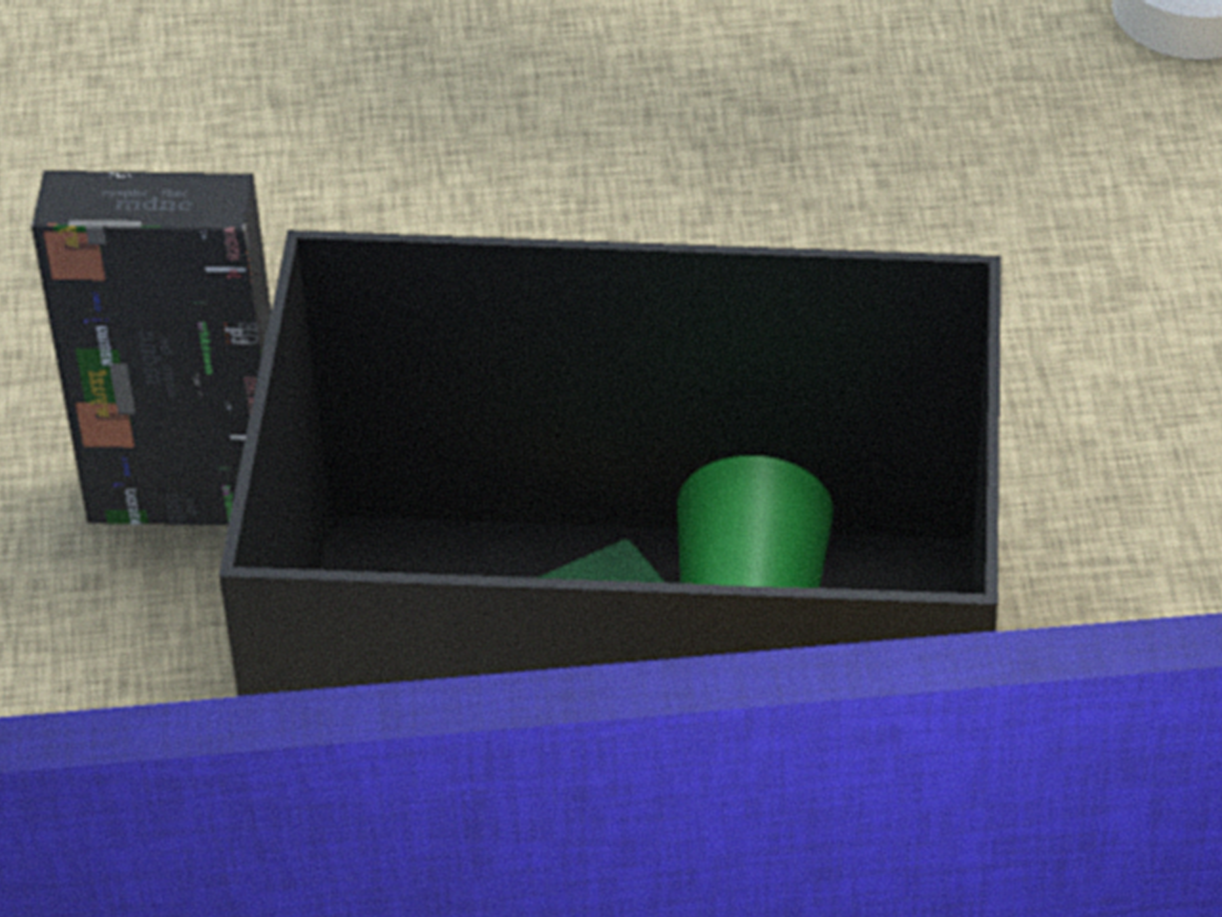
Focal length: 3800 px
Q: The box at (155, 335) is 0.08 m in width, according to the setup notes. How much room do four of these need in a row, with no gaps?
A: 0.32 m
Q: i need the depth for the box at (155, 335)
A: 1.46 m
